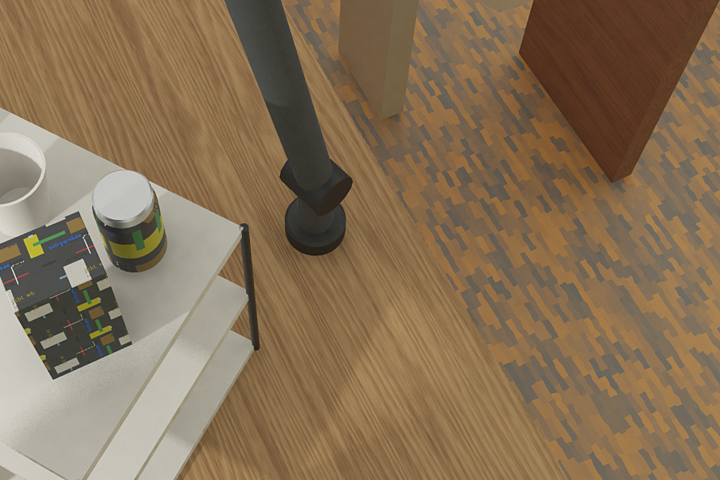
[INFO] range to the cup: 115.2 cm
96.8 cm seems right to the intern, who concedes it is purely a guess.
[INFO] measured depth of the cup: 115.2 cm
